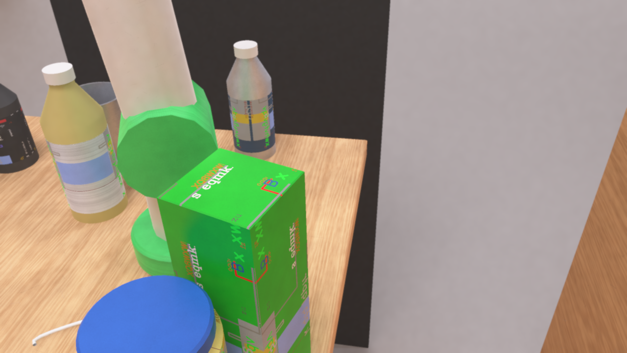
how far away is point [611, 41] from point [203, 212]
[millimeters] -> 3876 mm
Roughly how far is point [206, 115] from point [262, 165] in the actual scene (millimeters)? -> 165 mm
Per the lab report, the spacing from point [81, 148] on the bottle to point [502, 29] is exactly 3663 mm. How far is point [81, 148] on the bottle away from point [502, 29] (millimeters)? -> 3663 mm
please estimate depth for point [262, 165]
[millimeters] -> 356 mm
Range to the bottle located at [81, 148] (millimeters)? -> 577 mm
